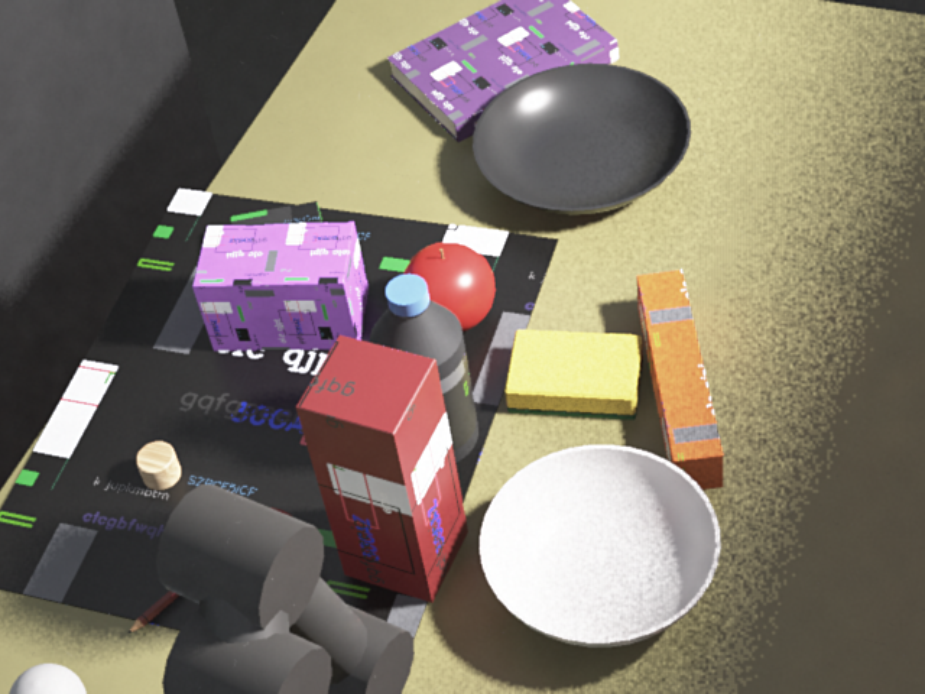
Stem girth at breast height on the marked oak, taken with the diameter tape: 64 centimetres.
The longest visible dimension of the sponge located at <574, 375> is 10.2 centimetres.
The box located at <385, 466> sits 114.6 centimetres from the camera.
